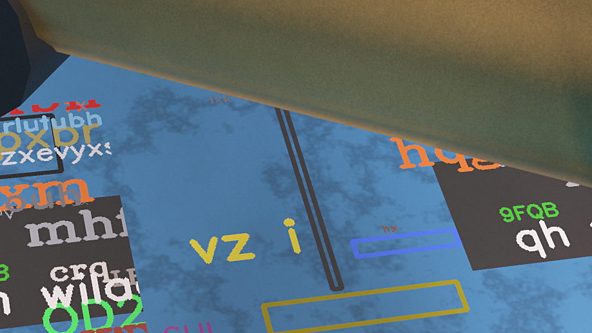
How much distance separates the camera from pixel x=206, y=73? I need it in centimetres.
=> 46.3cm.
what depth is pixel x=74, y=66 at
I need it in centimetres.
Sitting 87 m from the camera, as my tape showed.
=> I think there's been a mix-up: it looks like 86.9cm, not 87 m.
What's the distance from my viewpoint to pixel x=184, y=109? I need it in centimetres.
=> 85.5cm.
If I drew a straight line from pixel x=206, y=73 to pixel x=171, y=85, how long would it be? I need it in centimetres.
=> 40.7cm.
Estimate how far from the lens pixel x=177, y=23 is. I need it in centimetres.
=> 45.4cm.
